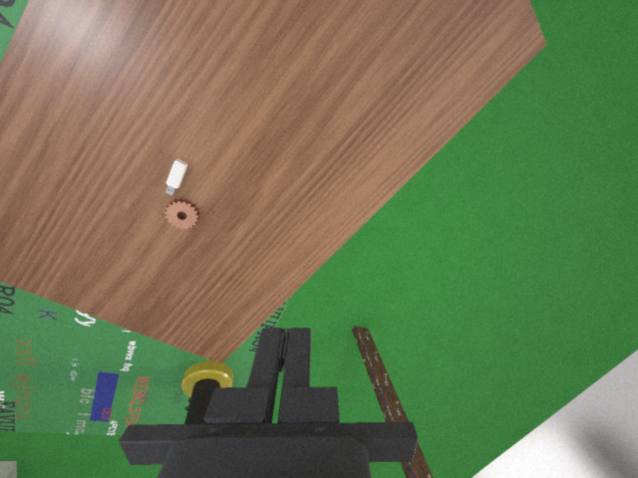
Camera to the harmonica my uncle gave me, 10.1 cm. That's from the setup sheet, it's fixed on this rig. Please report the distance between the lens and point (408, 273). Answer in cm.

176.1 cm.

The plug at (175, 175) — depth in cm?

32 cm.

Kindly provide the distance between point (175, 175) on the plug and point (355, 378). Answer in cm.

232.4 cm.

